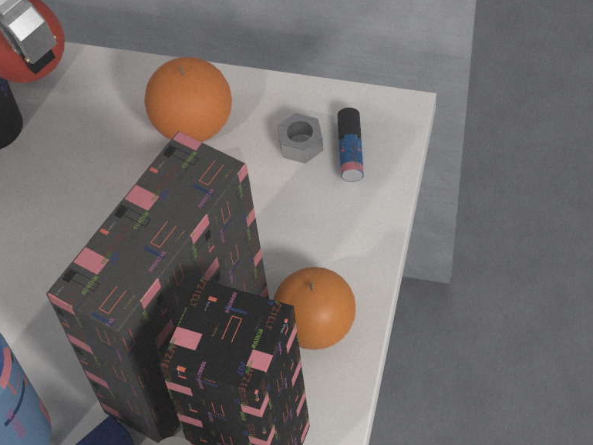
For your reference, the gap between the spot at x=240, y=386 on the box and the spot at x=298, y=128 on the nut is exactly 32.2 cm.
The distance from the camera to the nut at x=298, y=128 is 91.4 cm.
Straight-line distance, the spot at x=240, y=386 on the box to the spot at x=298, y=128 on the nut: 32.2 cm.
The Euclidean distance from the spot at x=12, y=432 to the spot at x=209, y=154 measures 20.4 cm.
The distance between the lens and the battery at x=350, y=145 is 89.1 cm.
